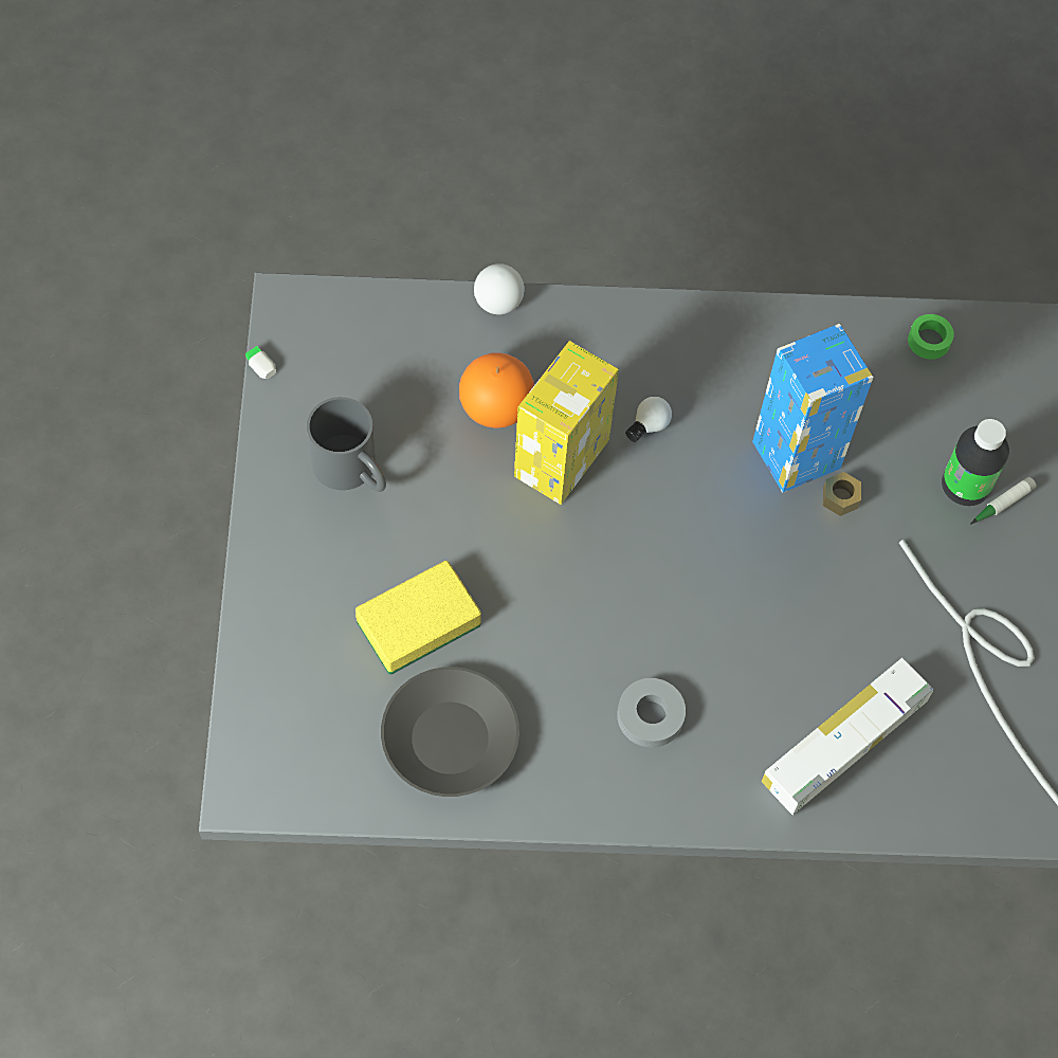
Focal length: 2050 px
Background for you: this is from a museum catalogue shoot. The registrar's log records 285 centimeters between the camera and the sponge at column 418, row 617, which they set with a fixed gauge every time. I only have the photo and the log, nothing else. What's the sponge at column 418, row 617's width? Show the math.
Depth: about 285.0 cm (your figure)
Edges: (401, 584), (436, 650)
Span in the image = sqrt((436 - 401)^2 + (650 - 584)^2) = 75 px
Real span = depth * span in the image / focal length = 285.0 * 75 / 2050 = 10.4 cm
